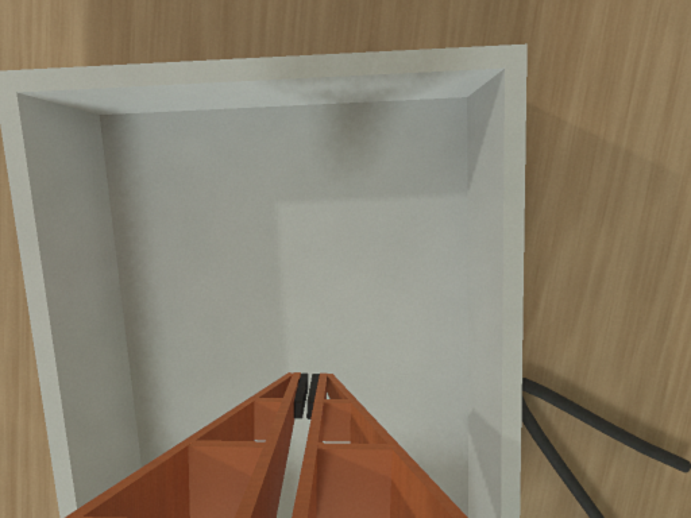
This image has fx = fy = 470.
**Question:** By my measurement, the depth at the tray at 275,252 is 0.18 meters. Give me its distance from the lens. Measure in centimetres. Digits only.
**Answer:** 18

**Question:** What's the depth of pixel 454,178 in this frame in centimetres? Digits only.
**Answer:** 17.4

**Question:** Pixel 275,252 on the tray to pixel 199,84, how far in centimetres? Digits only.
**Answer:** 6.9

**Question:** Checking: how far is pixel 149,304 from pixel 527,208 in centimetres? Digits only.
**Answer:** 14.9

